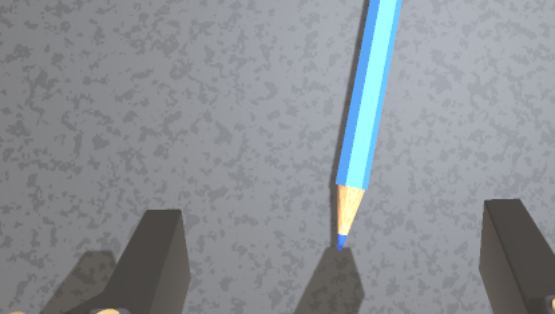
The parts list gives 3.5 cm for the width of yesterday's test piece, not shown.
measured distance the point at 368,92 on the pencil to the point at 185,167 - 6.1 cm
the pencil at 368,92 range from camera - 21.2 cm
